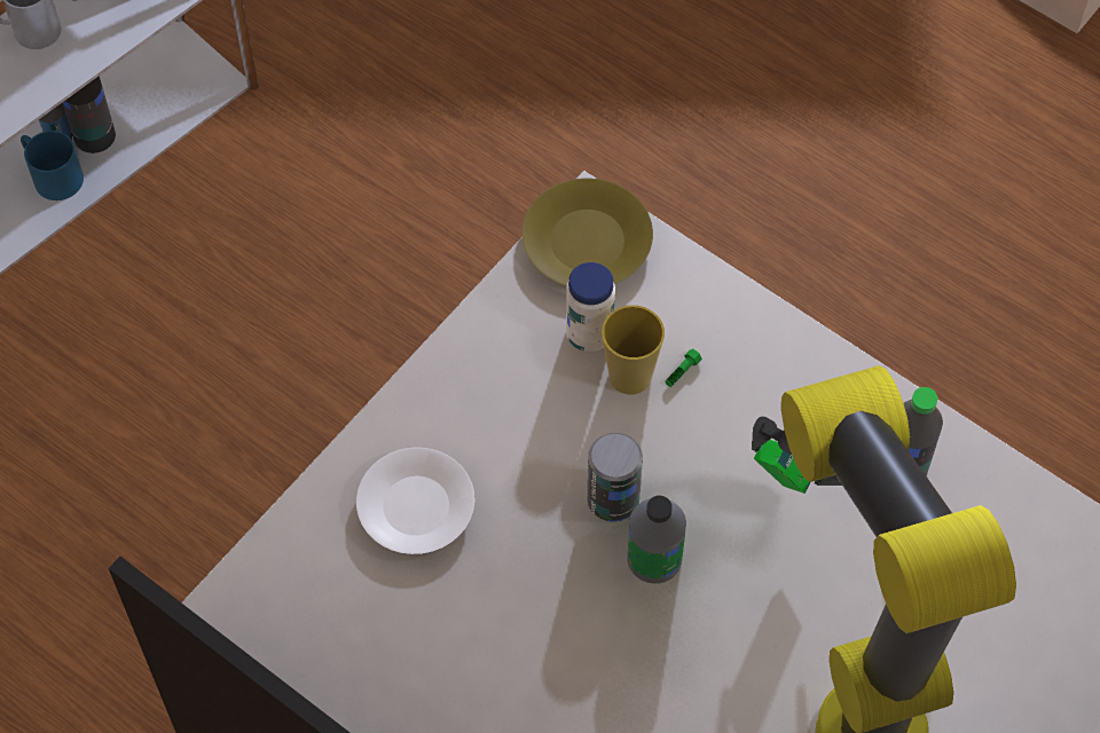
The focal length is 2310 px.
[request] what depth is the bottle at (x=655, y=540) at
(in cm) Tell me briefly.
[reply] That's 274 cm.
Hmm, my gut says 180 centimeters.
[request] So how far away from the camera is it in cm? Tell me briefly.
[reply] 274 cm or so.
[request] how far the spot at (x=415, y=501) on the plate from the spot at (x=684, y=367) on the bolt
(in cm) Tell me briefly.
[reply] Straight line: 39 cm.
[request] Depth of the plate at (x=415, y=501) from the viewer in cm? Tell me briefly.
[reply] The plate at (x=415, y=501) sits about 289 cm away.
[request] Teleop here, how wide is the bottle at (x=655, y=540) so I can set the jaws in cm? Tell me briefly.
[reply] 6 cm
